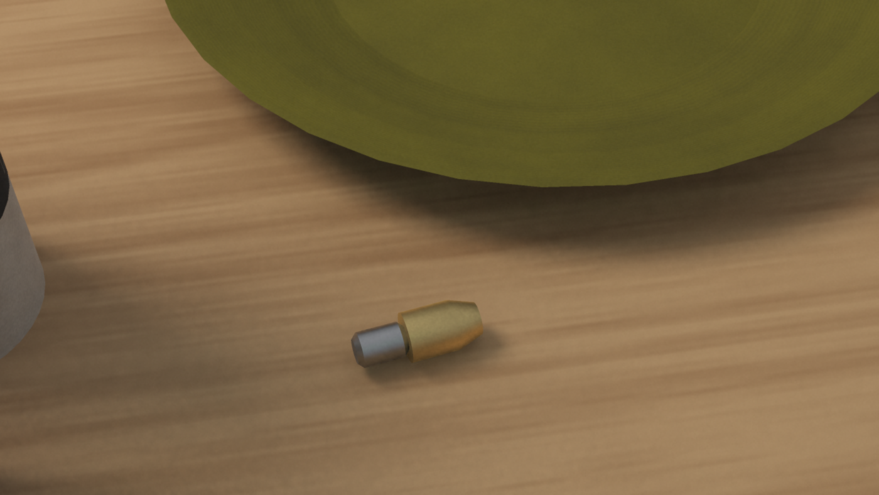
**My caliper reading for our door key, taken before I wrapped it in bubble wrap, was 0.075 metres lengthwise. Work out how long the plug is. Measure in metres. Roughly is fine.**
Around 0.03 metres, longest side.

